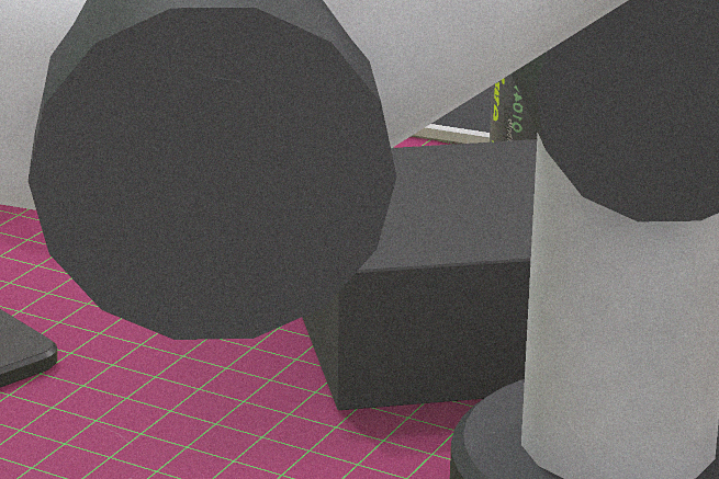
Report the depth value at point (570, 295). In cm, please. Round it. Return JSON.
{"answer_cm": 66}

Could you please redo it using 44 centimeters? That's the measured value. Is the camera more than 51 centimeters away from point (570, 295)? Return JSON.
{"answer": false}

